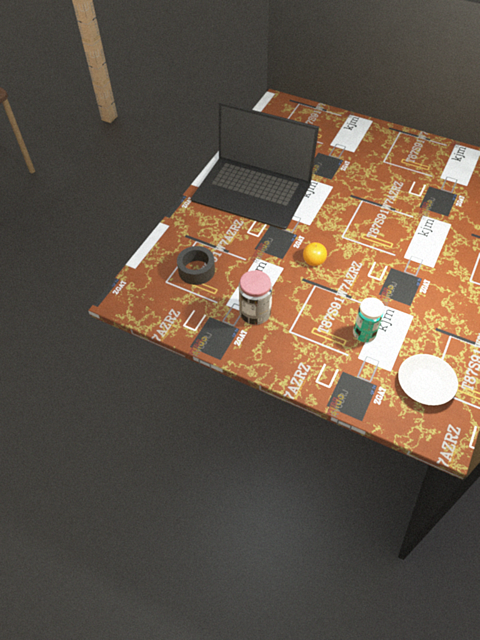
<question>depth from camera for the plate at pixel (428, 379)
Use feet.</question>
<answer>4.8</answer>
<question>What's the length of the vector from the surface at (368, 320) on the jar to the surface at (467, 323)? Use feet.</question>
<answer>1</answer>
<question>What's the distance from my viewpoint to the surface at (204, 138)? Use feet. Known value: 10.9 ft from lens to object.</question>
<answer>10.9</answer>
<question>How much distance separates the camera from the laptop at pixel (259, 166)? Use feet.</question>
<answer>6.5</answer>
